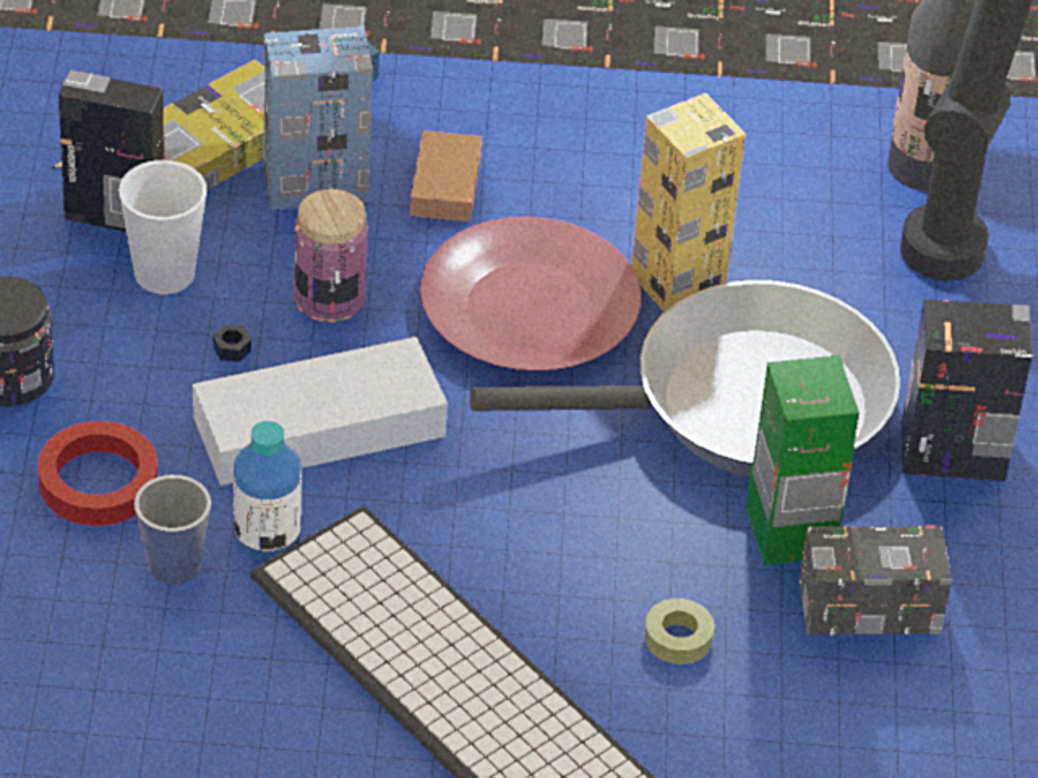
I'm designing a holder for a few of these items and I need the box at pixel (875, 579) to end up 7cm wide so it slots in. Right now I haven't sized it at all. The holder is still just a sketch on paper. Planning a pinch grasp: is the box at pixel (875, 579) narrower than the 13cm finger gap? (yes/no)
yes
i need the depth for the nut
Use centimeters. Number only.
348
